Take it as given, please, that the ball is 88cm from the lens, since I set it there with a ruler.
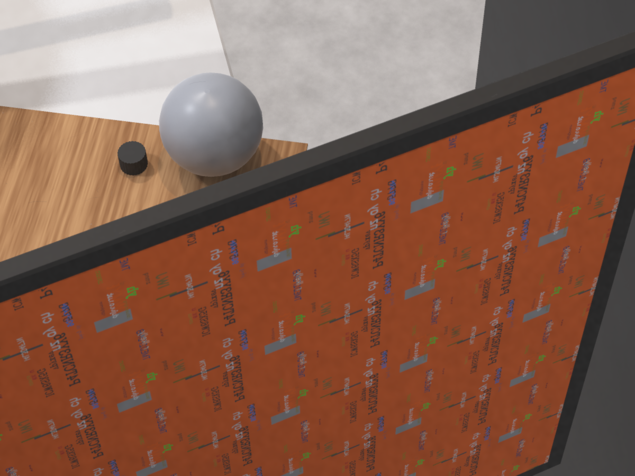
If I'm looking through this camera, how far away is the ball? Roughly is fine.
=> That's 88cm.
